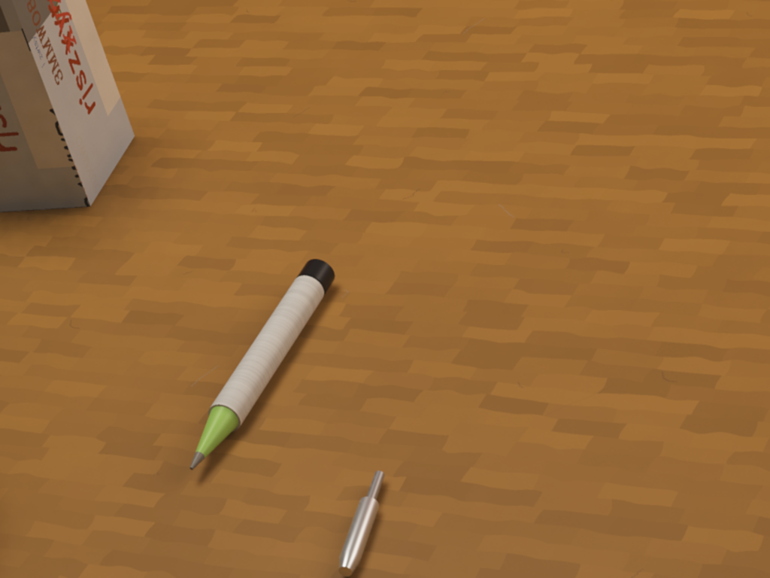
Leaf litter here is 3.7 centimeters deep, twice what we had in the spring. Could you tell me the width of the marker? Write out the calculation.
Distance from the camera ≈ 97.8 cm
Edge pixels: (244, 356), (272, 375)
Span in pixels = √((272 − 244)² + (375 − 356)²) = 34 px
Focal length ≈ 2330 px
Real span = distance from the camera × span in pixels ÷ focal length = 97.8 × 34 ÷ 2330 = 1.4 cm
